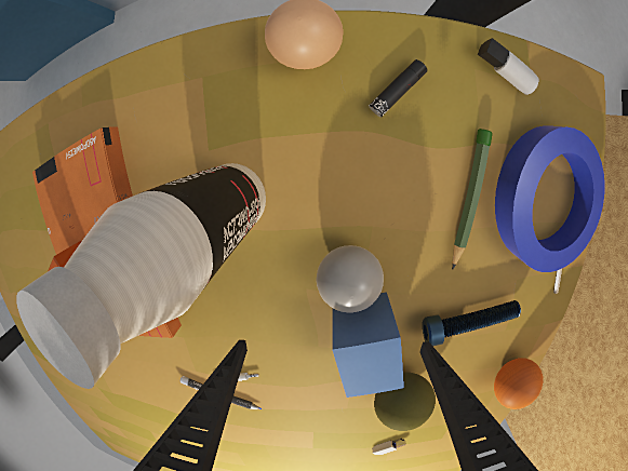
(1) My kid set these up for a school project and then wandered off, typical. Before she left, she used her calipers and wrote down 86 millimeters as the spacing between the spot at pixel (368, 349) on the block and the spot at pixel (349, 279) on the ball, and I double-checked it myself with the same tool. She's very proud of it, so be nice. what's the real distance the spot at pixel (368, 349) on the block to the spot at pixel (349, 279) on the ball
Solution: 86 millimeters
